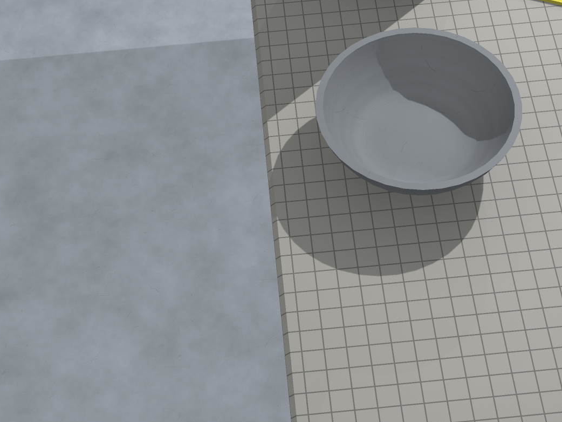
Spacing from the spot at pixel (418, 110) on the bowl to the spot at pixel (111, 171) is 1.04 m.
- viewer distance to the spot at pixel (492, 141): 0.45 m
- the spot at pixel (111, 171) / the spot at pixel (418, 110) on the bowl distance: 1.04 m
